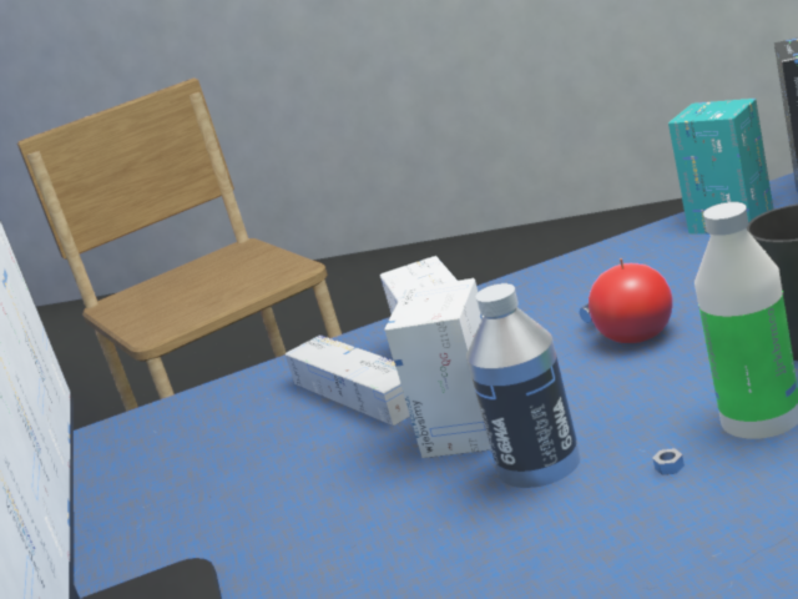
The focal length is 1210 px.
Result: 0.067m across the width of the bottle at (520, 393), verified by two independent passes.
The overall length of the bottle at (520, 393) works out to 0.161m.
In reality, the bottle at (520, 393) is 0.067m wide.
